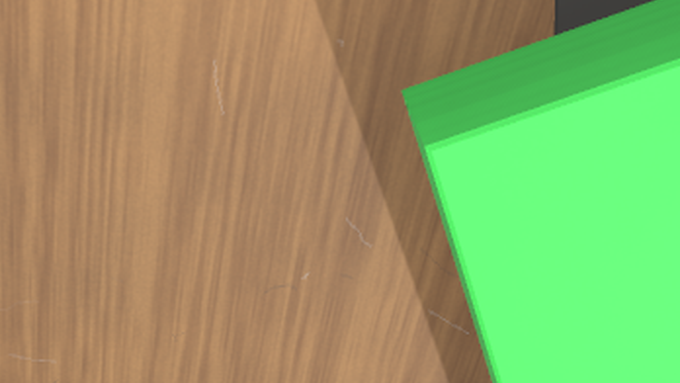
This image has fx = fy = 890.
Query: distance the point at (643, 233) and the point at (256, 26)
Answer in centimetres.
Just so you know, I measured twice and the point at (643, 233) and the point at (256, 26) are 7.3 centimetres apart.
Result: 7.3 centimetres
